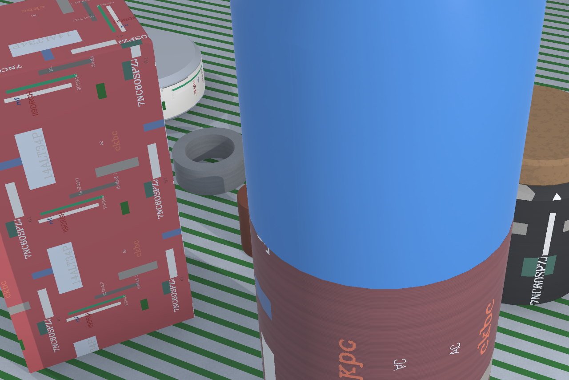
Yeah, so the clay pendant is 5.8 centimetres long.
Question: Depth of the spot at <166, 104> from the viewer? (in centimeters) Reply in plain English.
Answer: Approximately 60.5 centimetres.

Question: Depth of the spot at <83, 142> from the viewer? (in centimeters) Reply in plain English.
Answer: The depth is 37.7 centimetres.

